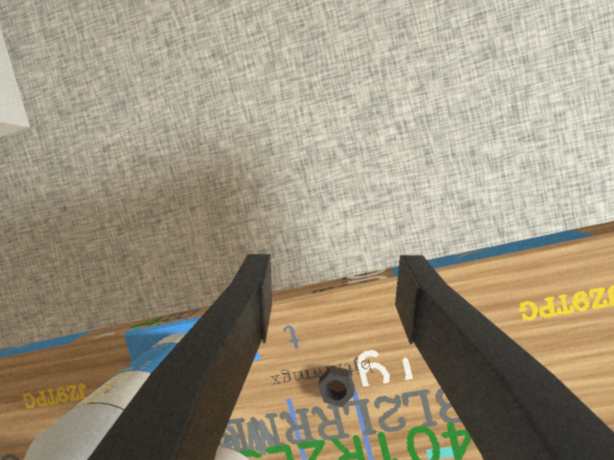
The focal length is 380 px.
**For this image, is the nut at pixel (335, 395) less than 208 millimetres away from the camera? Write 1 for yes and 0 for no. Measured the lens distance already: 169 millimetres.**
1

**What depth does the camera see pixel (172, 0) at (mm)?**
approx. 739 millimetres

